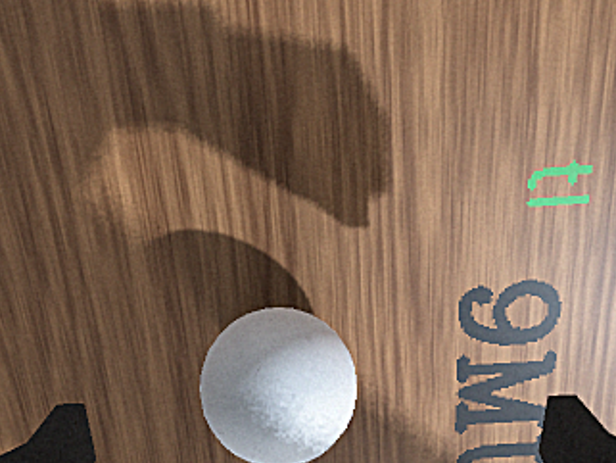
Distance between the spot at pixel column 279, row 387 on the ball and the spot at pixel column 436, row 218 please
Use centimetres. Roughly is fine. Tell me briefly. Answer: It comes to 6 cm.
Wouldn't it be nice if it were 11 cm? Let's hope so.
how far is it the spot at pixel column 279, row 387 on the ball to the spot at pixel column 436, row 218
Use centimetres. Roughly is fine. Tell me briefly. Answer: Around 6 cm.
